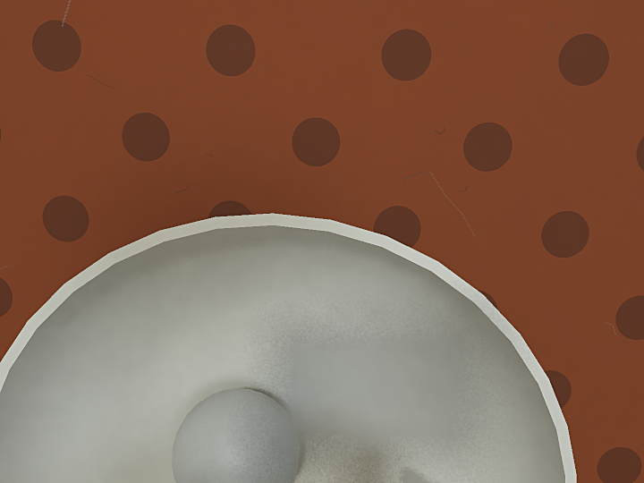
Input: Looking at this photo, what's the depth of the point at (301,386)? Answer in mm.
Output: Roughly 197 mm
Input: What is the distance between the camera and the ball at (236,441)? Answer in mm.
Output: Roughly 163 mm
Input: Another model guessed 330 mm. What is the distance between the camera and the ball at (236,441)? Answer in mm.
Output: Roughly 163 mm
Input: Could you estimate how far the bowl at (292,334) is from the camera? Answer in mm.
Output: Roughly 194 mm
